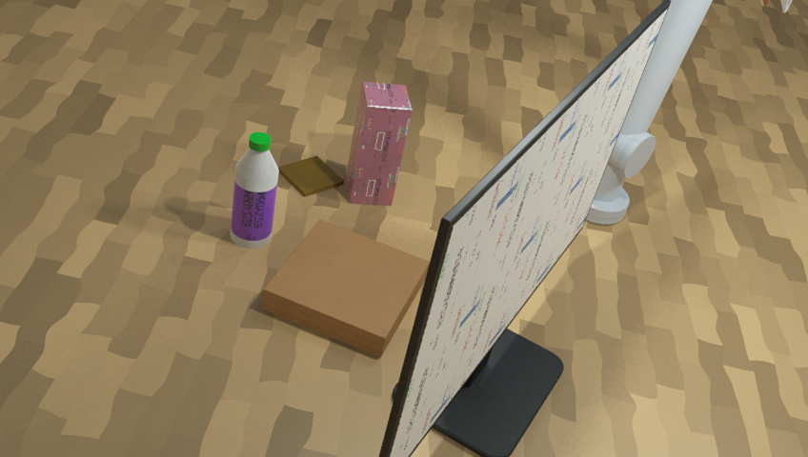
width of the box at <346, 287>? 7.3 inches
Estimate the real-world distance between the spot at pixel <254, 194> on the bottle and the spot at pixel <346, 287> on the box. 7.3 inches
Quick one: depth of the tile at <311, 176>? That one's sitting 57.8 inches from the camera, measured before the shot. 57.8 inches
